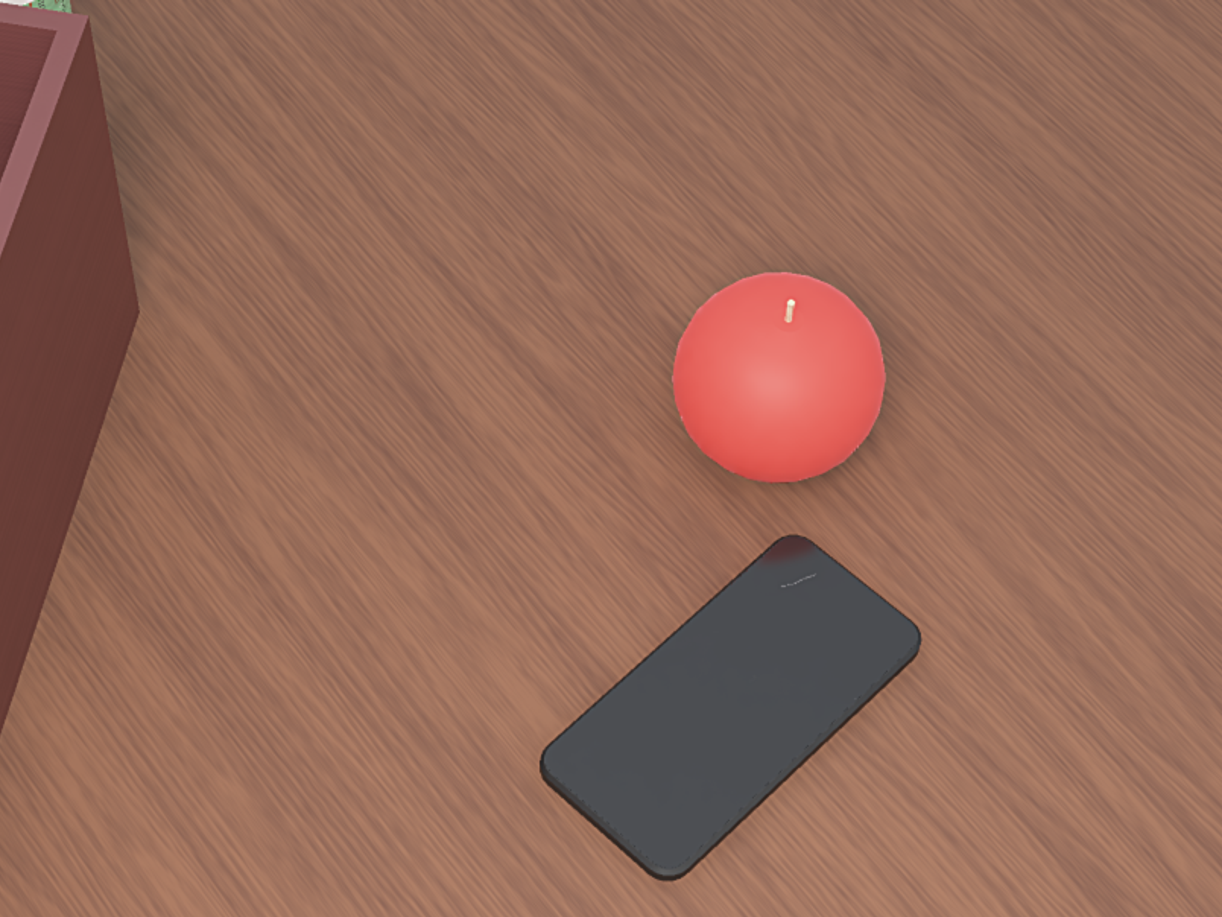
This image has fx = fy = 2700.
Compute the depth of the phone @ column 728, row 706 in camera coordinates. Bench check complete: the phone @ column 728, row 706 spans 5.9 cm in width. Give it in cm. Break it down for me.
True size = 5.9 cm (your figure)
Edges: (668, 638), (794, 771)
Apparent size = sqrt((794 - 668)^2 + (771 - 638)^2) = 183 px
Distance from the camera = focal length * true size / apparent size = 2700 * 5.9 / 183 = 87.0 cm
